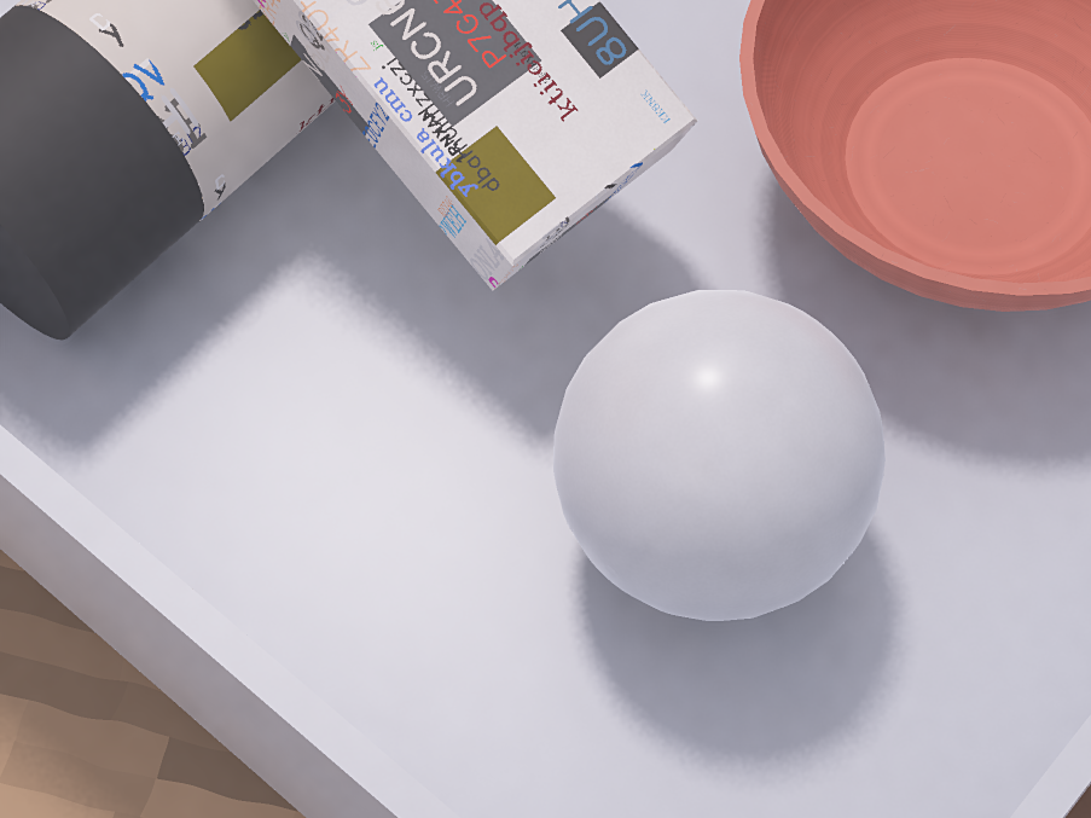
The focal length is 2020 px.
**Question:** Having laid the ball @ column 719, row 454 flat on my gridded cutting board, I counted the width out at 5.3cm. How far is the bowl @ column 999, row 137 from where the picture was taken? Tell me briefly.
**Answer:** 39.2cm.

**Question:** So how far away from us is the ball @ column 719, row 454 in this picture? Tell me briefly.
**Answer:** That's 30.6cm.

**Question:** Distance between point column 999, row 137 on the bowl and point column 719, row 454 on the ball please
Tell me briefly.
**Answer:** I get 12.1cm.

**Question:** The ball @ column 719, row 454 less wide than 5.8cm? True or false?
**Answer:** True

